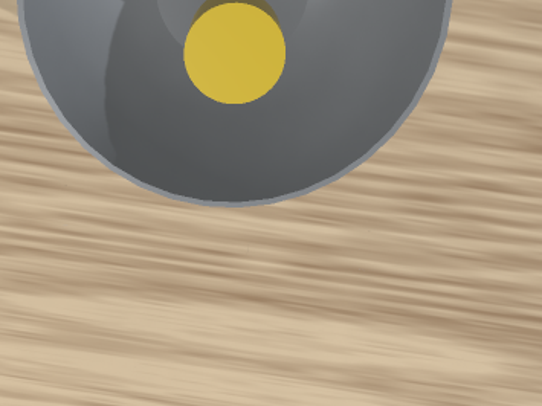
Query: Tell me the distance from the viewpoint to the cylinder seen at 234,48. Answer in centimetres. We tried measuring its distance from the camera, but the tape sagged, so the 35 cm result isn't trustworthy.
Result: The z-distance from the camera to the cylinder seen at 234,48 is 37.1 cm.
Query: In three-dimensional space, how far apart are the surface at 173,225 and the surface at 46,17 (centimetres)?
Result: The straight-line distance between the surface at 173,225 and the surface at 46,17 is 15.2 cm.
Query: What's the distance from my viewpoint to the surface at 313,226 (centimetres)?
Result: The surface at 313,226 is at a depth of 46.4 cm.
